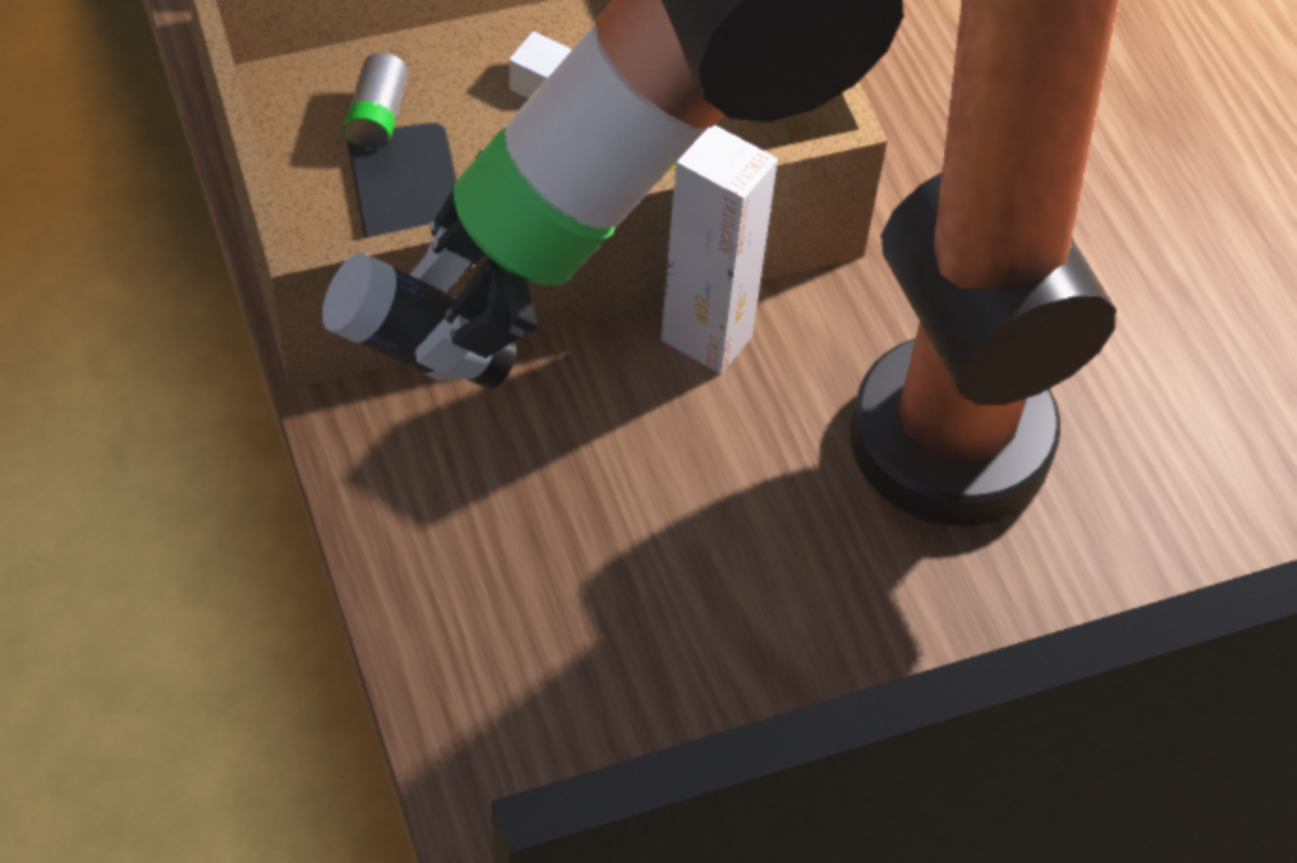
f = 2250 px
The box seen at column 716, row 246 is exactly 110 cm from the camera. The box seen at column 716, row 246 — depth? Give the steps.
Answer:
Distance ~ 110.0 cm, as given
Answer: 110.0 cm
